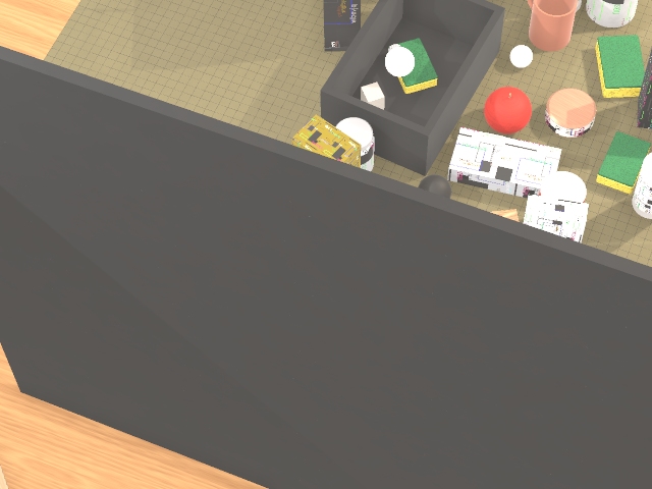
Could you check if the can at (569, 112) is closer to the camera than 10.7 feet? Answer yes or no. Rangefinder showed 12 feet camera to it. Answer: No.
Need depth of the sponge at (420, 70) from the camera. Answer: Roughly 12.2 feet.
